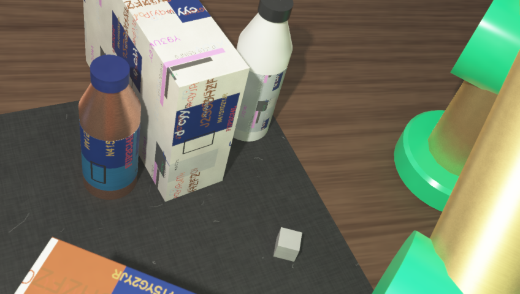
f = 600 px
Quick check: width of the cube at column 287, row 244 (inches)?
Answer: Probably around 0.9in.
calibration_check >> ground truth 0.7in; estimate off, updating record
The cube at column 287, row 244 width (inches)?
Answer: Using the given value, 0.7in.
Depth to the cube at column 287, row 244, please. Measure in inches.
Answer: The depth is 17in.
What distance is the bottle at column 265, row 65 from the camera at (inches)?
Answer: That's 17.3in.
